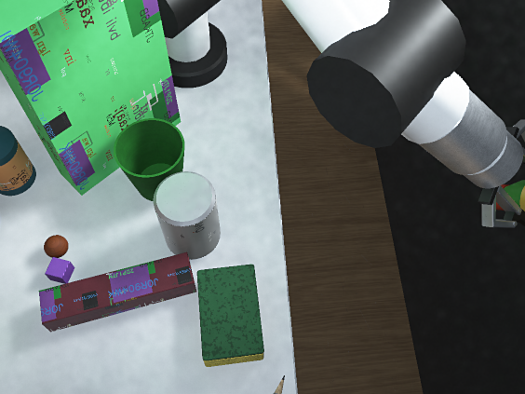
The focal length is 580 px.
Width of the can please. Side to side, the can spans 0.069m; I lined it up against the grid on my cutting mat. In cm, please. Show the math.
Real span: about 6.9 cm (given)
Answer: 6.9 cm
